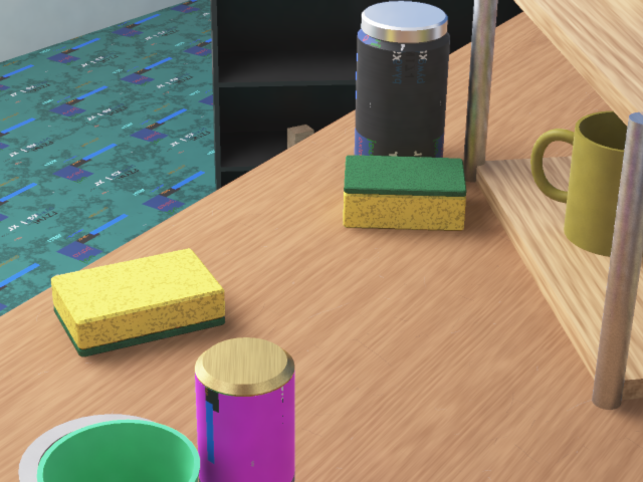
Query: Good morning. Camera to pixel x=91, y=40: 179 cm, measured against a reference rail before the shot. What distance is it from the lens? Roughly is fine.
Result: 179 cm.
